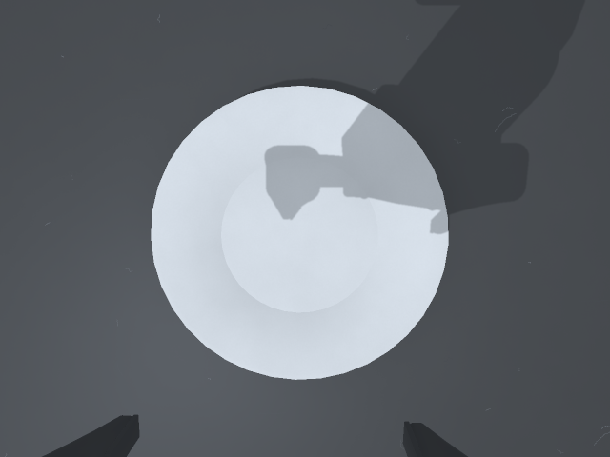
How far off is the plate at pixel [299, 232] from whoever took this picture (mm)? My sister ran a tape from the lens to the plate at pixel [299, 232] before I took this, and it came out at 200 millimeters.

200

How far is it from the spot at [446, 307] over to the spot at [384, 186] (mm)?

83

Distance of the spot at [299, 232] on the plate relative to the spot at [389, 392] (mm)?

114

